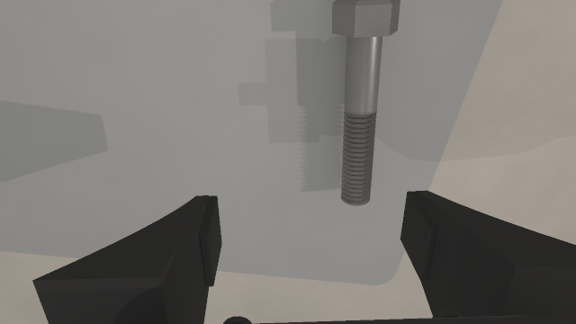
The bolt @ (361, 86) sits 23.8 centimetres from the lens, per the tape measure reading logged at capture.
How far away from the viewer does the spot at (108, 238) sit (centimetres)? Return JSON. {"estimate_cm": 31.6}
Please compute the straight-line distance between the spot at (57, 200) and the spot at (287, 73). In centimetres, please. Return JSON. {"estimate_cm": 20.3}
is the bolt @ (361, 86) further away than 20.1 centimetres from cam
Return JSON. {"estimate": true}
